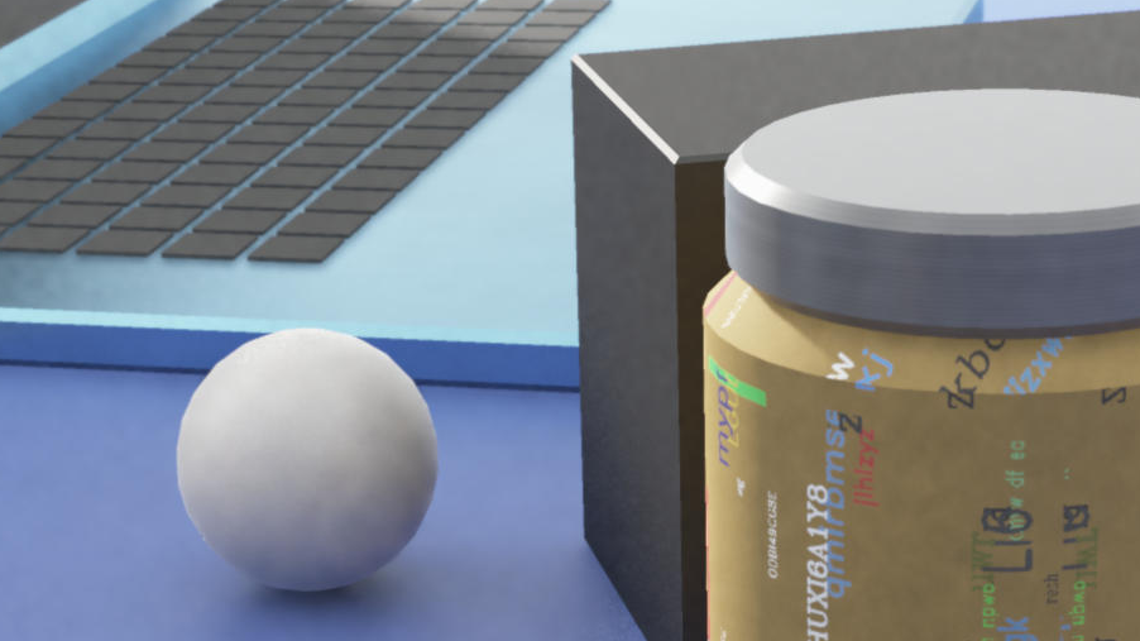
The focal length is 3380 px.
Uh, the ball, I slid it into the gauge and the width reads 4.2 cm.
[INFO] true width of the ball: 4.2 cm
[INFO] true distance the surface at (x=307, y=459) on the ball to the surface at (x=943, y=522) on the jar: 15.4 cm
